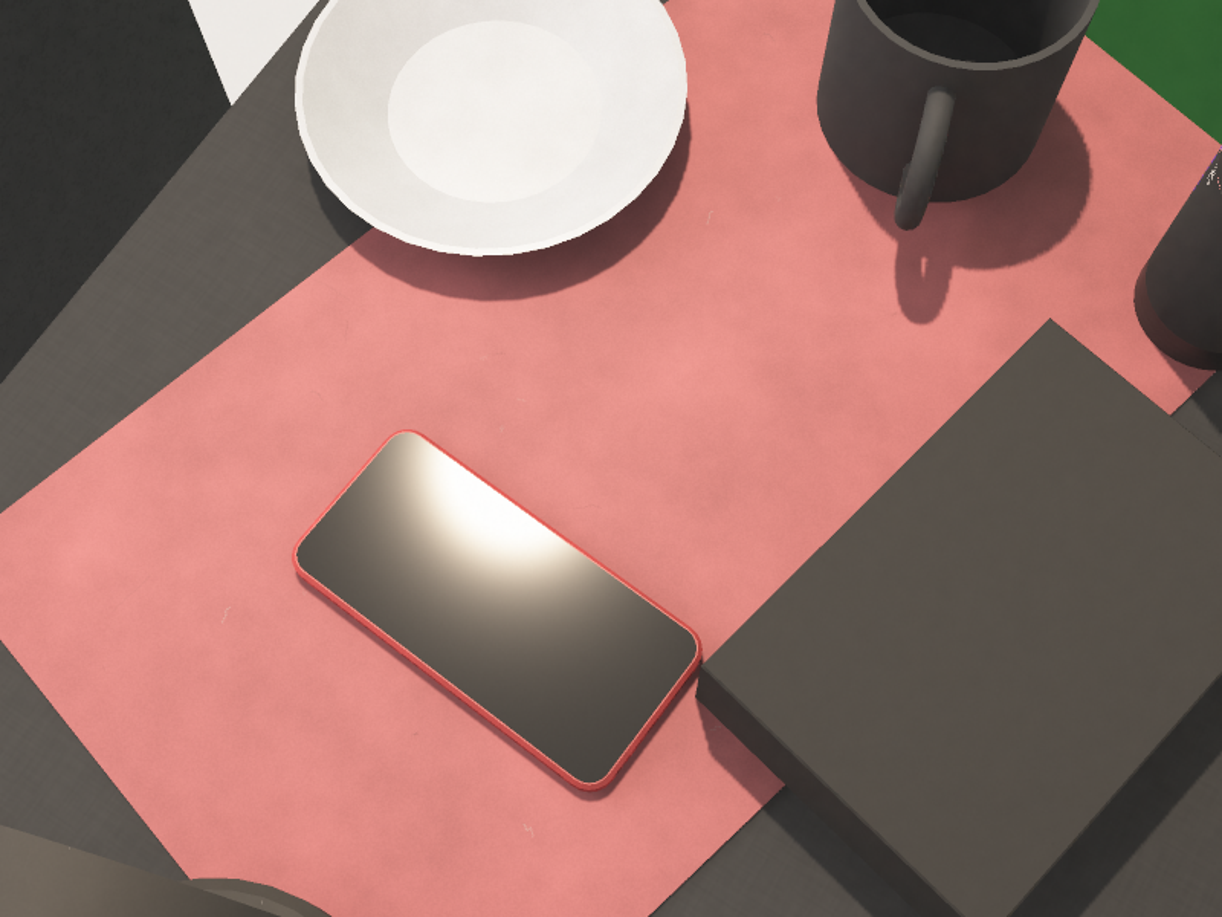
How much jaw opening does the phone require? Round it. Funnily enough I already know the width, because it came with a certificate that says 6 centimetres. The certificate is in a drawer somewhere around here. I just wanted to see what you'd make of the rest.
6 centimetres
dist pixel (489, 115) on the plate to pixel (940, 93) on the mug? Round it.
16 centimetres
